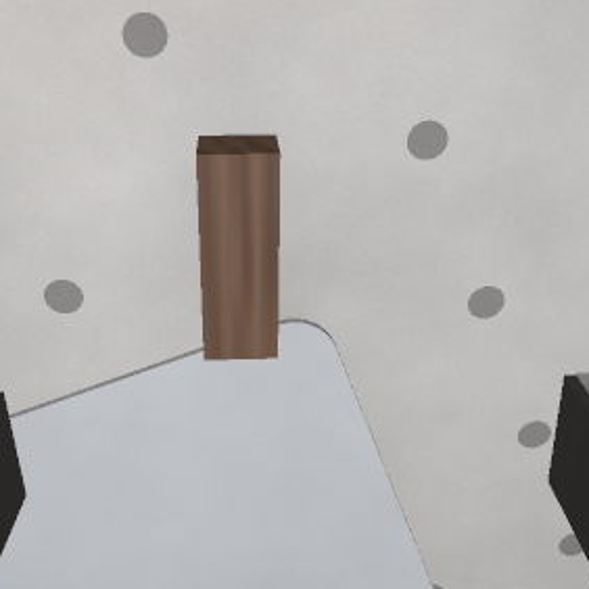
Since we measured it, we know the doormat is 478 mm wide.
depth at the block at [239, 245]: 162 mm.
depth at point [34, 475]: 211 mm.
